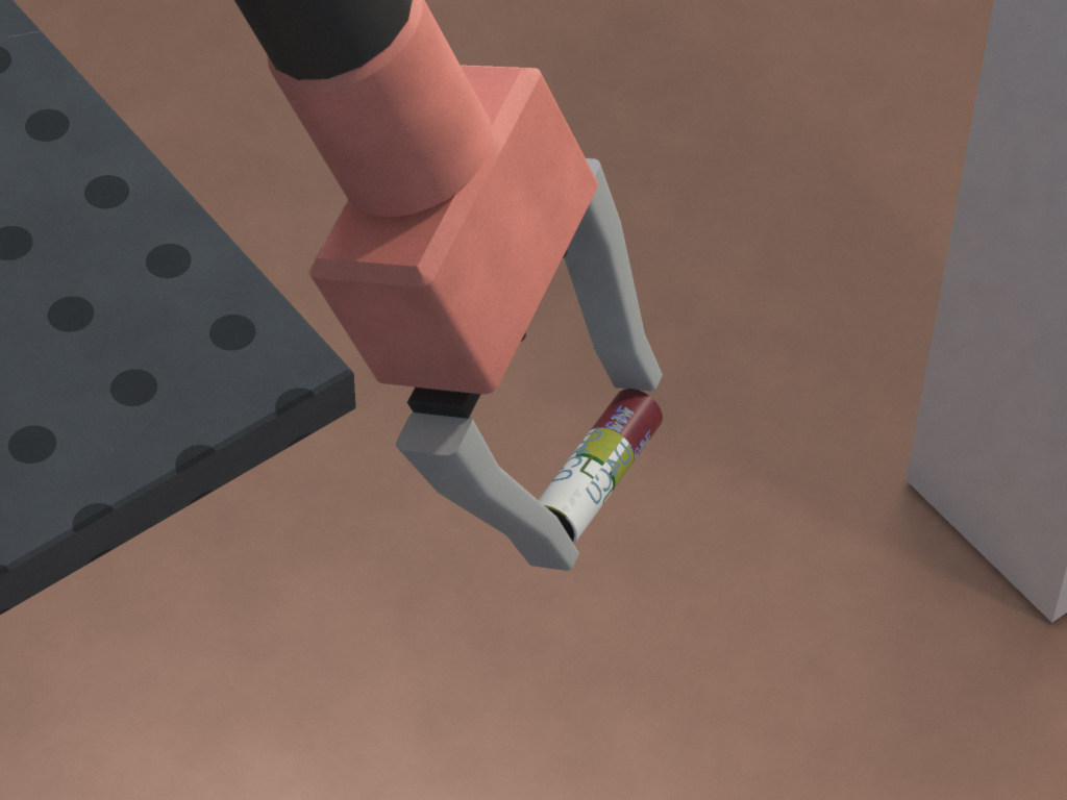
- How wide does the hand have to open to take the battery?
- 1.8 cm
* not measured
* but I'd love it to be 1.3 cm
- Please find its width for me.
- 1.8 cm
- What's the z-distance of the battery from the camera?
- 101.8 cm
